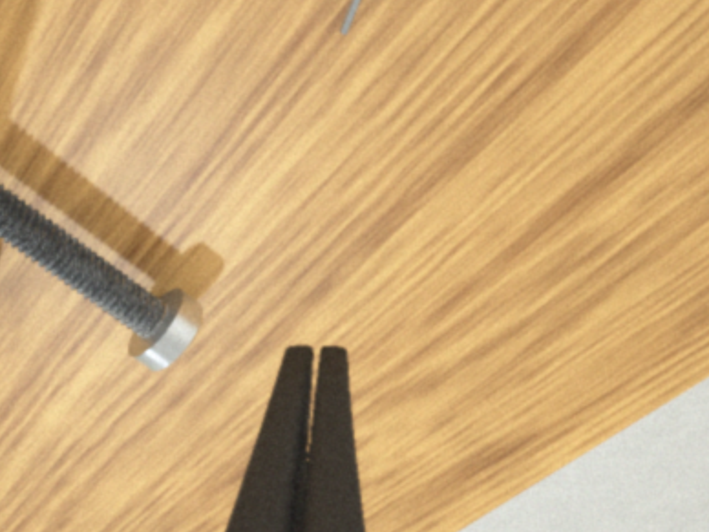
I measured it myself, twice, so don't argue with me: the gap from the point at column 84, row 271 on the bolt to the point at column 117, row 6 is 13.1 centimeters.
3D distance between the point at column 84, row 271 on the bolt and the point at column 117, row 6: 13.1 centimeters
